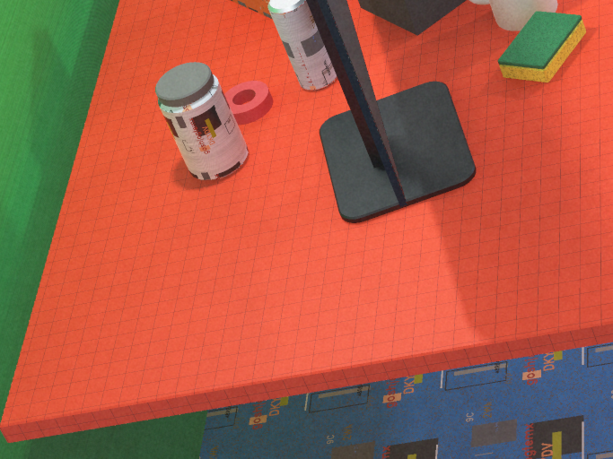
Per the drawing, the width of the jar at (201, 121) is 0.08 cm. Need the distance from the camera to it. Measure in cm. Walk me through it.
0.08 cm can't be right, so I'll go by the picture.
Actual span ~ 7.8 cm
Edge pixels: (172, 134), (229, 108)
Apparent span = sqrt((229 - 172)**2 + (134 - 108)**2) = 63 px
Focal length ~ 2240 px
Distance = focal length * actual span / apparent span = 2240 * 7.8 / 63 = 277.3 cm
